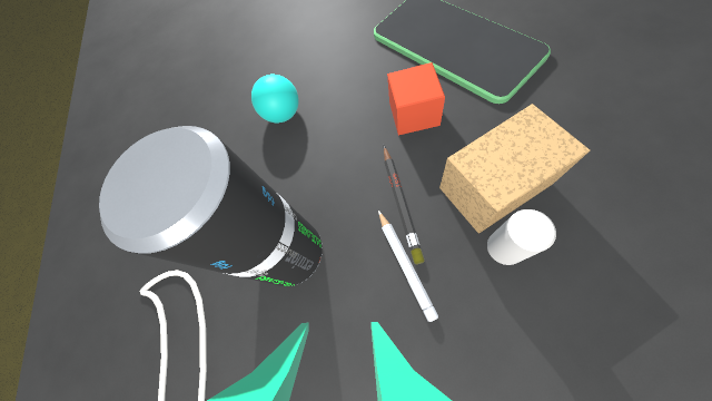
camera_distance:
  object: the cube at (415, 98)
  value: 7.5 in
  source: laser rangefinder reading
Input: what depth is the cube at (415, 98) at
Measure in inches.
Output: 7.5 in
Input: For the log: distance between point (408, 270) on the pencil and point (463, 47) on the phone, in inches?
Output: around 7.5 in
